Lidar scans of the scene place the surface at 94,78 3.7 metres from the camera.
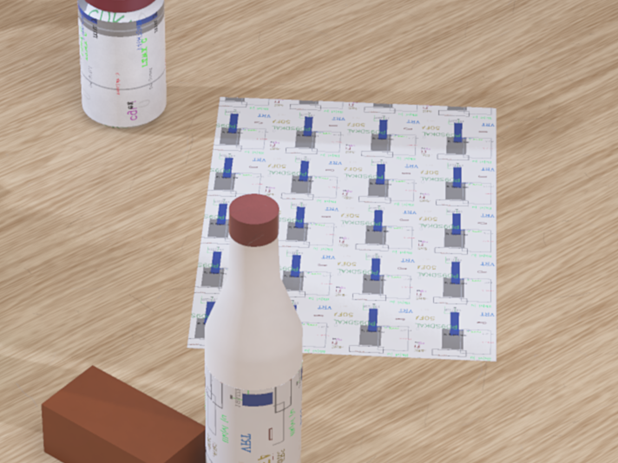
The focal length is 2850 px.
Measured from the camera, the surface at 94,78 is 3.7 metres away.
